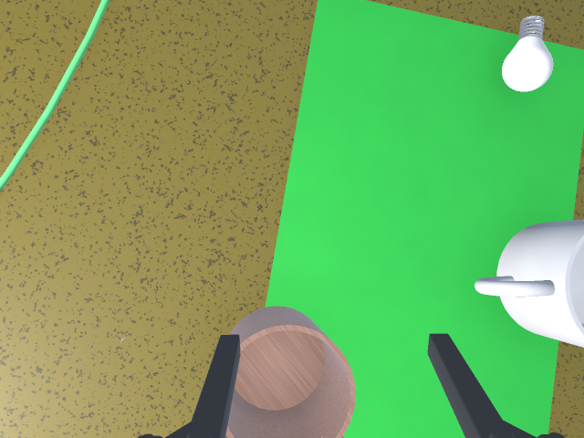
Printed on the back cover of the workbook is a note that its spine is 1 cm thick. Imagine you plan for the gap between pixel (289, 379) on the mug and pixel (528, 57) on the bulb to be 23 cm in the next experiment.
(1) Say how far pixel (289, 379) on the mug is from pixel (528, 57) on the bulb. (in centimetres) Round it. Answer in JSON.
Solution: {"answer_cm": 29}
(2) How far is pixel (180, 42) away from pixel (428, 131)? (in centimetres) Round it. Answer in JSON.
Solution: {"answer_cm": 20}
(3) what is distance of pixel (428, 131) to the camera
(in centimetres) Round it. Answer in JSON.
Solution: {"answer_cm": 36}
